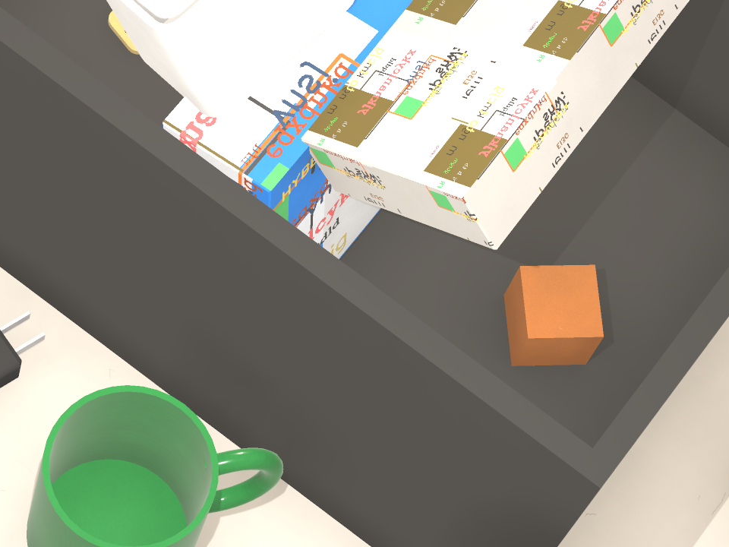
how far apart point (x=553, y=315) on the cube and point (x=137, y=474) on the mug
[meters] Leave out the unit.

0.21

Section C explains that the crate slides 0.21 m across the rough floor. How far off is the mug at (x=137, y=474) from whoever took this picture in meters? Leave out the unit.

1.5

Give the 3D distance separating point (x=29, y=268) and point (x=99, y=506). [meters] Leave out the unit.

0.12

